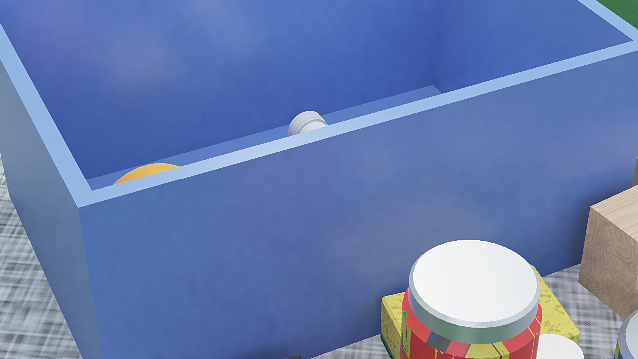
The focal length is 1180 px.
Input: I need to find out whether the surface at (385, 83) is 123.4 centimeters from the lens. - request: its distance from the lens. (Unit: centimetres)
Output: I'd estimate 100.5 centimeters.
